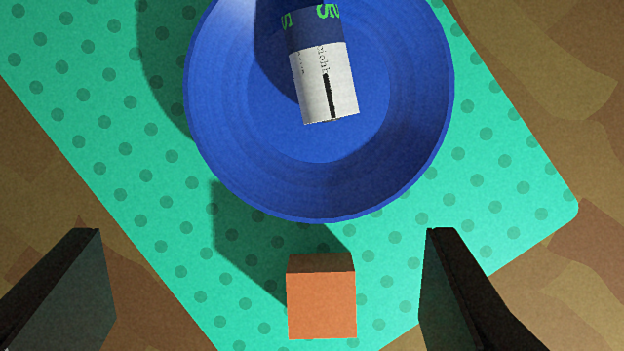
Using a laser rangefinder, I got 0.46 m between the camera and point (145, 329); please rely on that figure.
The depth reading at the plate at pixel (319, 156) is 0.43 m.
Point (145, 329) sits 0.46 m from the camera.
